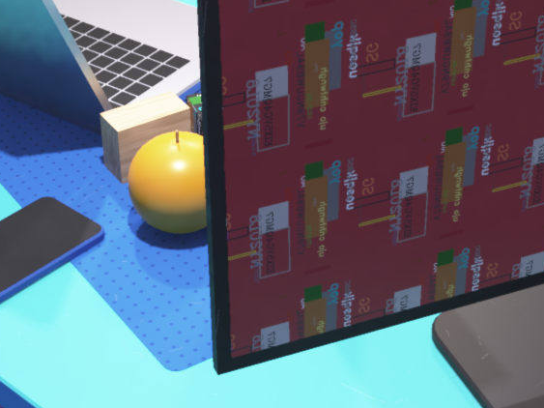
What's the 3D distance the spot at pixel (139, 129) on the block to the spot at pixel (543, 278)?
15 in
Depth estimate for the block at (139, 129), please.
46.9 in
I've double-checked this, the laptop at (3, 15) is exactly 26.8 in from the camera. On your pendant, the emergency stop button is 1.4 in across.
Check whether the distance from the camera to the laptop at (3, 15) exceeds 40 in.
No
